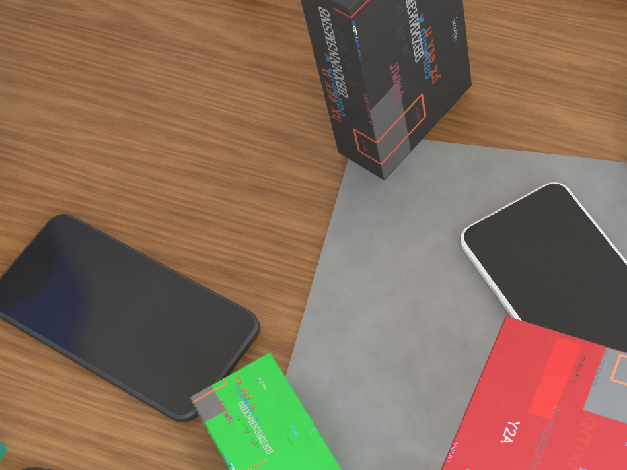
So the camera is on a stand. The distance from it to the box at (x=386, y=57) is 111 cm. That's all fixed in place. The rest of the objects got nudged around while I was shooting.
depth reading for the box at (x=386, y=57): 111 cm
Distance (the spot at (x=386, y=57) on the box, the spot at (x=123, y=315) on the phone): 29.8 cm
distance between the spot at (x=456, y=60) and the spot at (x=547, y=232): 16.9 cm
